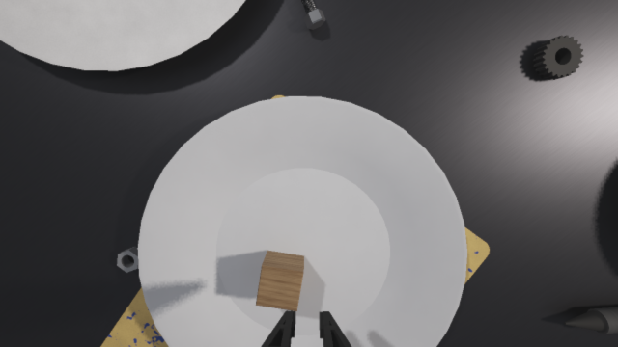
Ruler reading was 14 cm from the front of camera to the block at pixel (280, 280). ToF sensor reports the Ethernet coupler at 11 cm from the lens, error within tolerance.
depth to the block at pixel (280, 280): 14 cm
